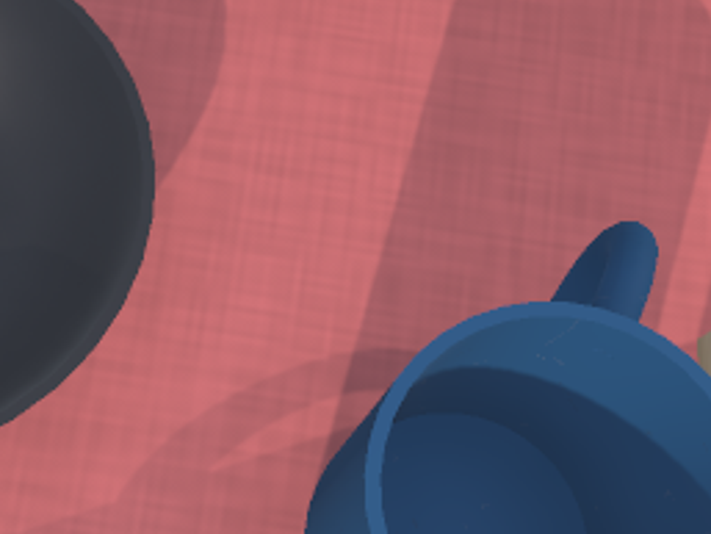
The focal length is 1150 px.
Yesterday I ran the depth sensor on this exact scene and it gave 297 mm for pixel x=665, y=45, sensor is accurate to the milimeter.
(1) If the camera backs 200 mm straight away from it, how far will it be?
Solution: Going by the figure you gave, it's 497 mm.
